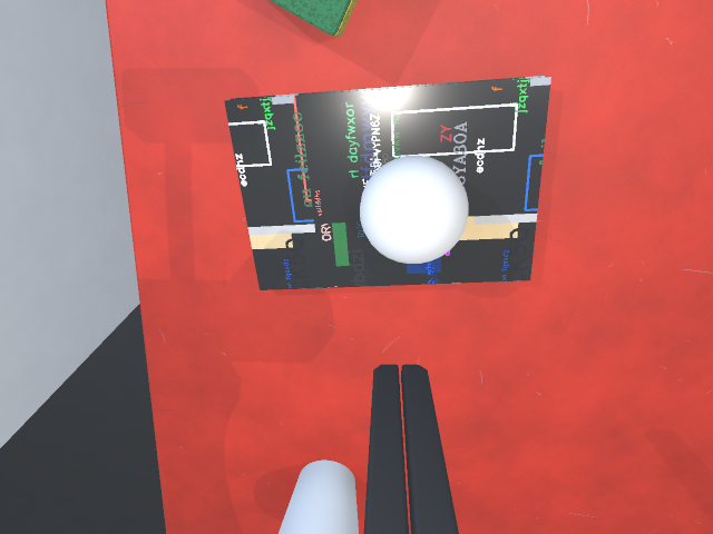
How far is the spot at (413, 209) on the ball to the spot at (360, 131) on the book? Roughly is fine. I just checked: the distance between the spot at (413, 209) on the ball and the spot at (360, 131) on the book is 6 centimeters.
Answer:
6 centimeters
